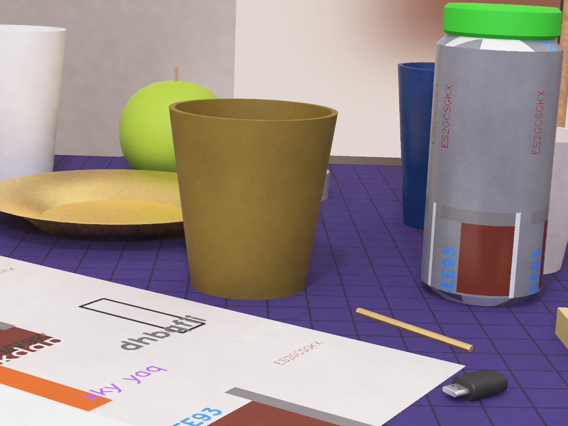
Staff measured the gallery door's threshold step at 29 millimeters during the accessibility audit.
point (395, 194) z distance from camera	813 millimeters.
